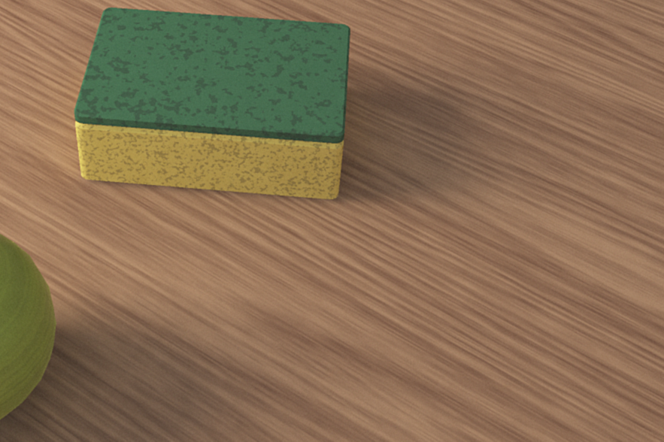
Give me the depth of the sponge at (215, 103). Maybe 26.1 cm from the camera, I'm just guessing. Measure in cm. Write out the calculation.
Actual size ~ 11.2 cm
Opposite edges: (79, 93), (345, 112)
Size in pixels = sqrt((345 - 79)**2 + (112 - 93)**2) = 267 px
Focal length ~ 1210 px
Distance = focal length * actual size / size in pixels = 1210 * 11.2 / 267 = 50.8 cm
